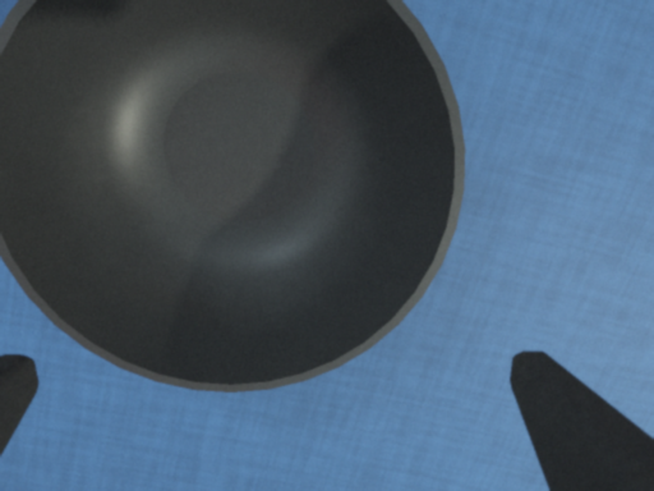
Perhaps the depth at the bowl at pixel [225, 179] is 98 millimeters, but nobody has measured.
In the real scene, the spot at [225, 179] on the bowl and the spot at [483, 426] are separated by 160 millimeters, point to point.
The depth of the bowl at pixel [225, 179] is 221 millimeters.
